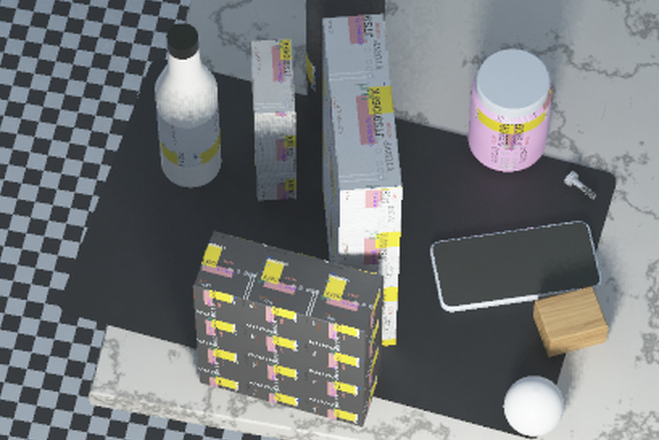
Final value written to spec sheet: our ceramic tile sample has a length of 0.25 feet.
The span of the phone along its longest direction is 0.5 feet.
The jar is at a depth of 10 feet.
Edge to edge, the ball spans 0.2 feet.
